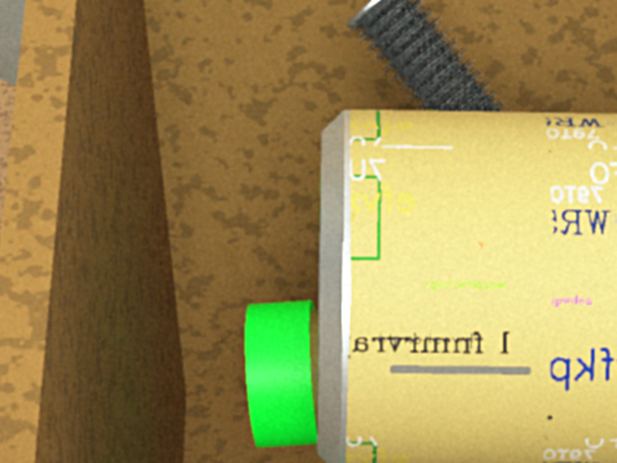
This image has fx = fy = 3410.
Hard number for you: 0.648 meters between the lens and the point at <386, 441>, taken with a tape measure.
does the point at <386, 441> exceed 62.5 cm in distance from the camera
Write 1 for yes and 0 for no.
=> 1
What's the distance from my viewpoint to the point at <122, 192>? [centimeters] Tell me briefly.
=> The point at <122, 192> has a depth from the camera of 77.8 cm.
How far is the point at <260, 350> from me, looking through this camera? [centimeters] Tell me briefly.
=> Measured from the camera, the point at <260, 350> is 76.3 cm away.
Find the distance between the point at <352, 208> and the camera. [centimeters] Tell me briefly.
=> Relative to the camera, the point at <352, 208> sits at a depth of 63.9 cm.
